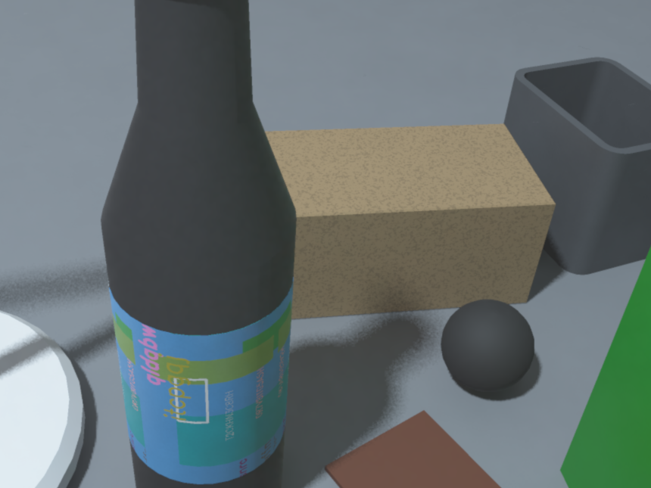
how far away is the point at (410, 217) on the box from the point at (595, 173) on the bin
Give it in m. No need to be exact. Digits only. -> 0.11
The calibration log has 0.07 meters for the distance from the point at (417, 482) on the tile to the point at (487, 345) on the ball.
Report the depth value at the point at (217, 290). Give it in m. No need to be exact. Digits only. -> 0.25
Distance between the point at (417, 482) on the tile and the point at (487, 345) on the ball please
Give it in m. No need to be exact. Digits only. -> 0.07
